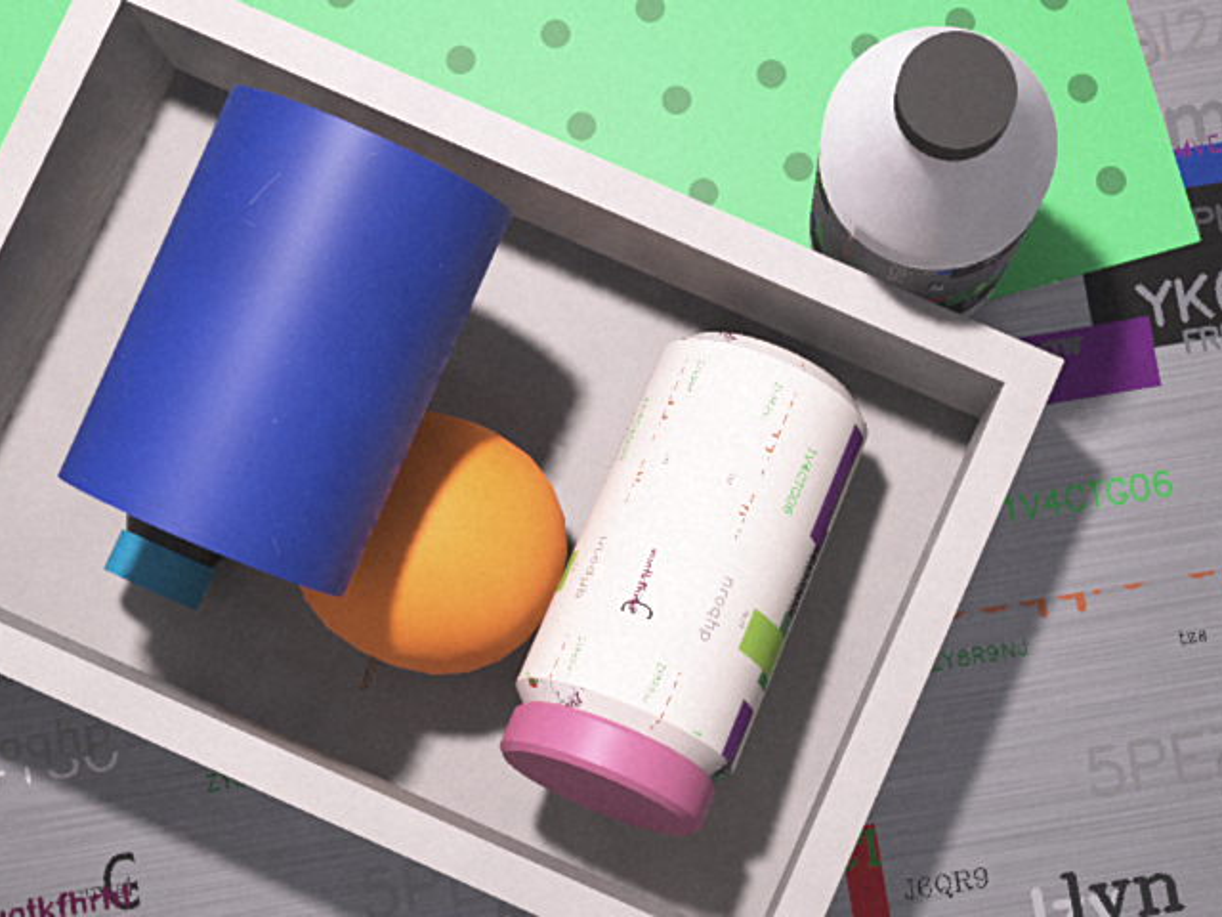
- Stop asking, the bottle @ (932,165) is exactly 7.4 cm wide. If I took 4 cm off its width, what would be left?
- 3.4 cm
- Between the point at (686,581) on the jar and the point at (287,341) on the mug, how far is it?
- 15.9 cm
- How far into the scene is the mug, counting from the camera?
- 75.5 cm
